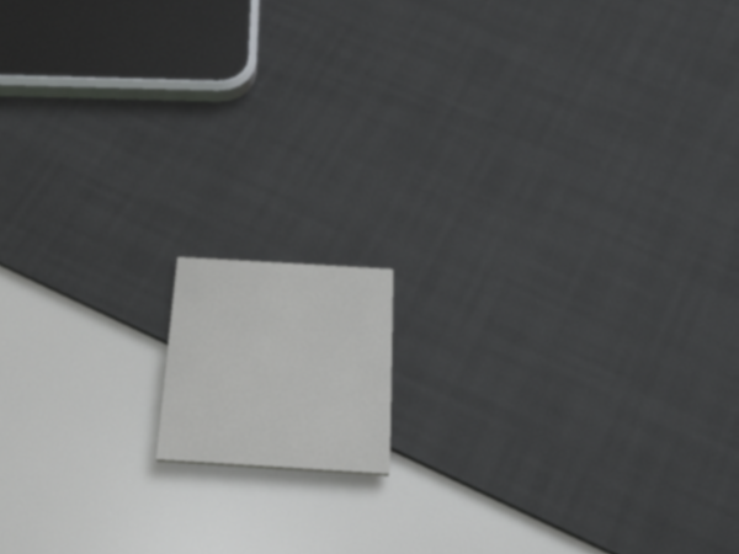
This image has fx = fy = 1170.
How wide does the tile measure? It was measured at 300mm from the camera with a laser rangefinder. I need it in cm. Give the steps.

Distance ≈ 30.0 cm (from the question)
Edges: (167, 360), (391, 372)
Size in pixels = √((391 - 167)² + (372 - 360)²) = 224 px
Actual size = distance × size in pixels / focal length = 30.0 × 224 / 1170 = 5.7 cm
